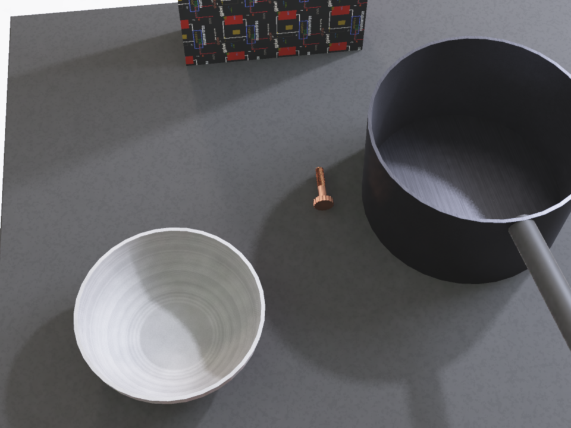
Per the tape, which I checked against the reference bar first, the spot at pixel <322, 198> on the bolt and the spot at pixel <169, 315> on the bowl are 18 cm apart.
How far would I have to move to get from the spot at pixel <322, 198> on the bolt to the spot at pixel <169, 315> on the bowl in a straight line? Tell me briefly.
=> The answer is 18 cm.
